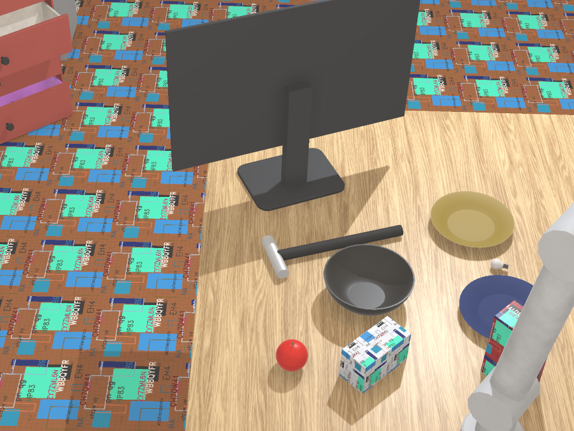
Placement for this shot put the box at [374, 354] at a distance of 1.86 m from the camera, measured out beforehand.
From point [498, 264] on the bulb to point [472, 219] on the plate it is 0.15 m.
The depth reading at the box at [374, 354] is 1.86 m.
